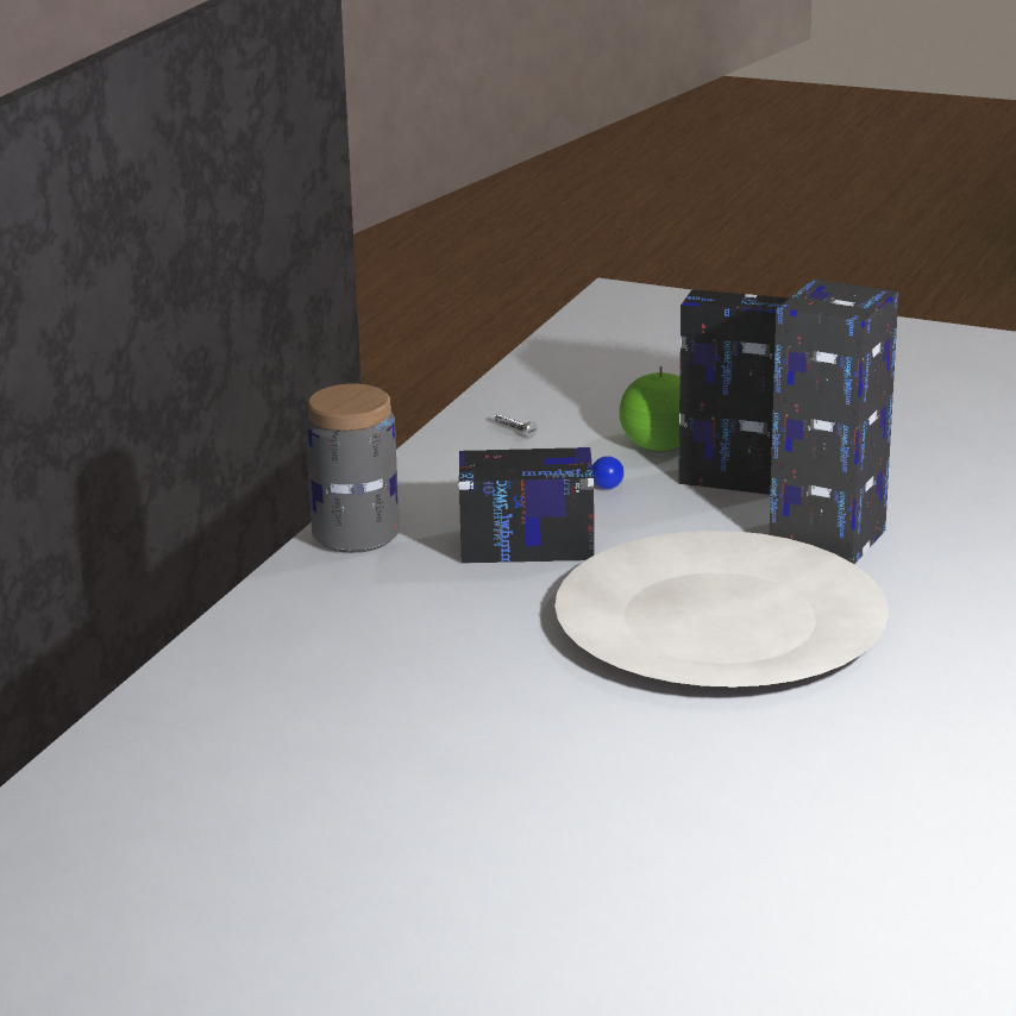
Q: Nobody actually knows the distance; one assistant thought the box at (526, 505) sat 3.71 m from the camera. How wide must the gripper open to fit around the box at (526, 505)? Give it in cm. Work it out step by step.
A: Depth: about 198.5 cm
Opposite edges: (459, 506), (592, 503)
Size in the image = sqrt((592 - 459)^2 + (506 - 503)^2) = 133 px
Focal length: about 2340 px
Real size = depth * size in the image / focal length = 198.5 * 133 / 2340 = 11.3 cm
